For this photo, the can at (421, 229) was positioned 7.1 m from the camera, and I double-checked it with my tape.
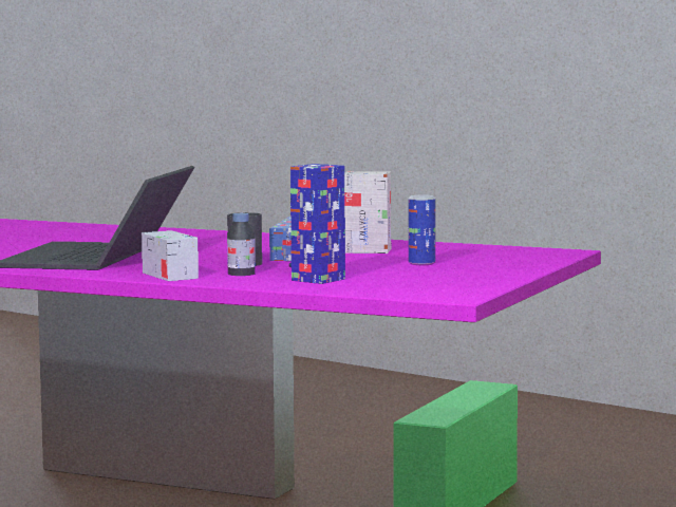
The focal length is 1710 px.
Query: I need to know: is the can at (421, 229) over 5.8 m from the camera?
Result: Yes.
